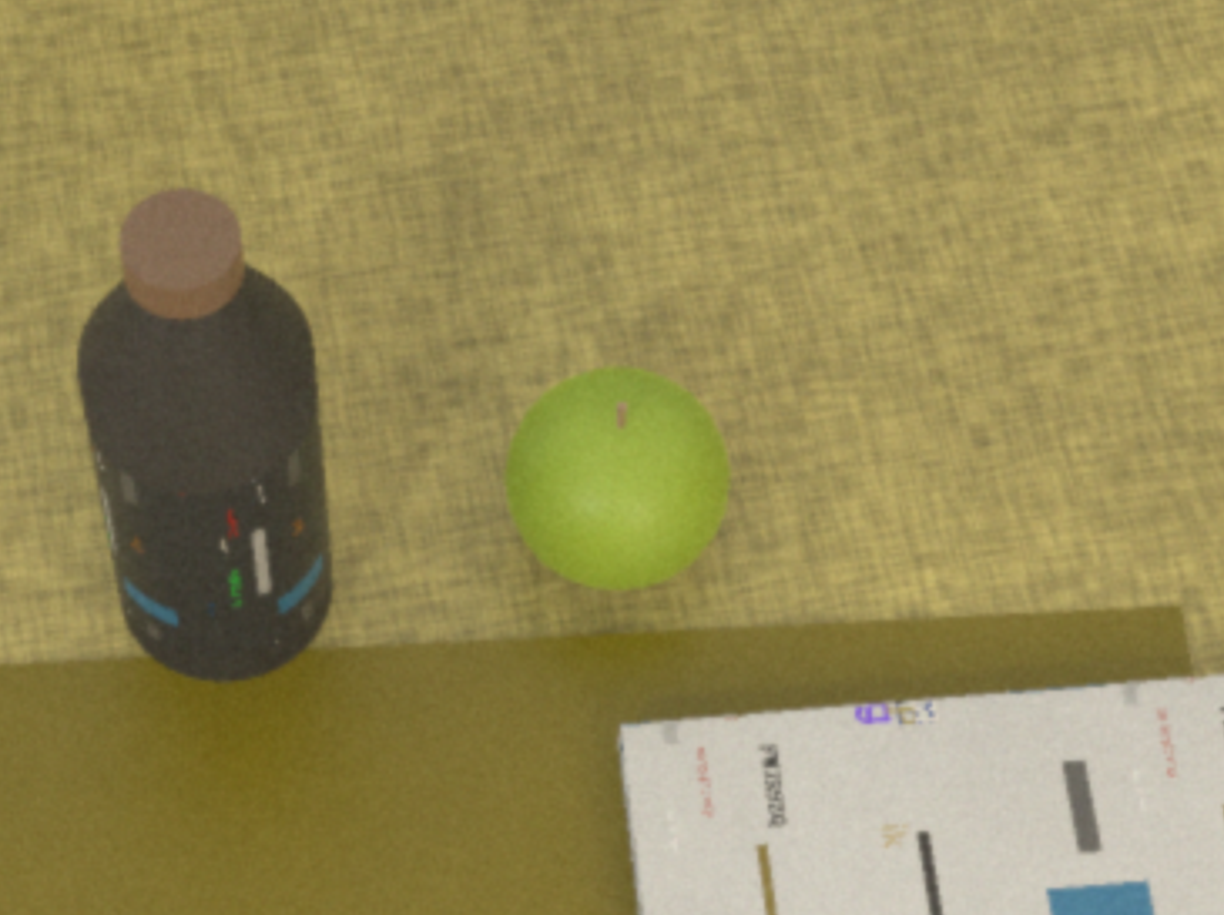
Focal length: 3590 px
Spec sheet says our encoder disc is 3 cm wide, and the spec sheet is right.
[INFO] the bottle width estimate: 6 cm.
